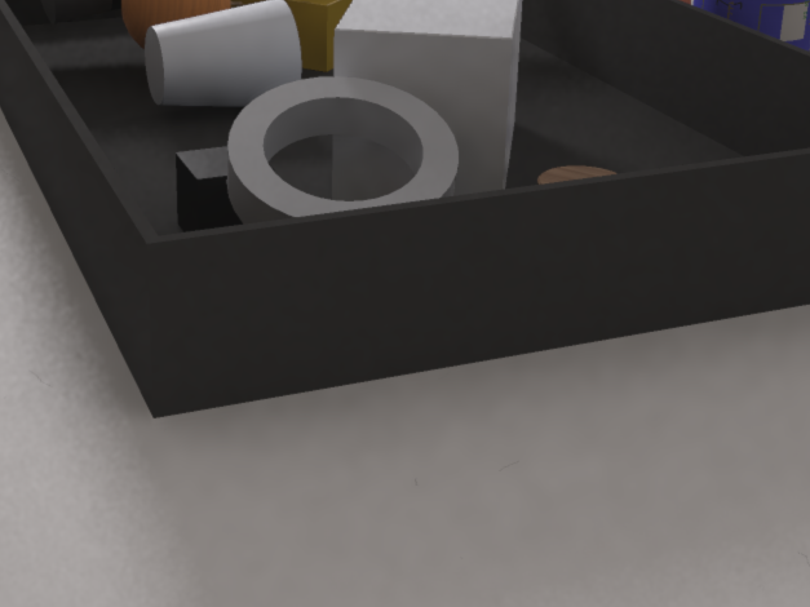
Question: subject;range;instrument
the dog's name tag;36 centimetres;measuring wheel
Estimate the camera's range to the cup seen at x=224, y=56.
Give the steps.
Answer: Real size ≈ 9.5 cm
Edge pixels: (148, 77), (298, 44)
Size in pixels = √((298 − 148)² + (77 − 44)²) = 154 px
Focal length ≈ 1390 px
Distance from the camera = focal length × real size / size in pixels = 1390 × 9.5 / 154 = 85.7 cm
